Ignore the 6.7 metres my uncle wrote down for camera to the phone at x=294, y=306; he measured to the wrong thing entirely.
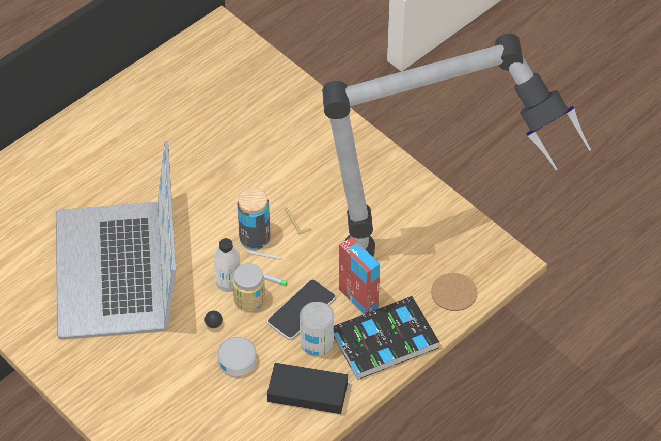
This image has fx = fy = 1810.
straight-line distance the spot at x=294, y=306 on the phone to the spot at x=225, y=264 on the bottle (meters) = 0.18
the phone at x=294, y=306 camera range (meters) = 4.05
